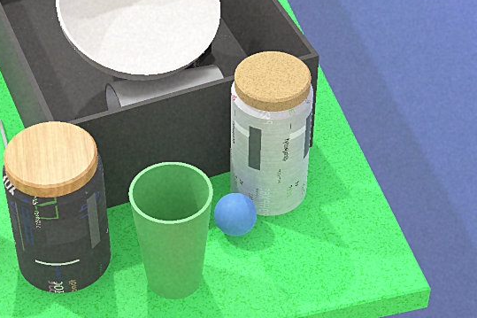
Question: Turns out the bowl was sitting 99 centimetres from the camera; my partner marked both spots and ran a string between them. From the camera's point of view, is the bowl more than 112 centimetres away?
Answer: no

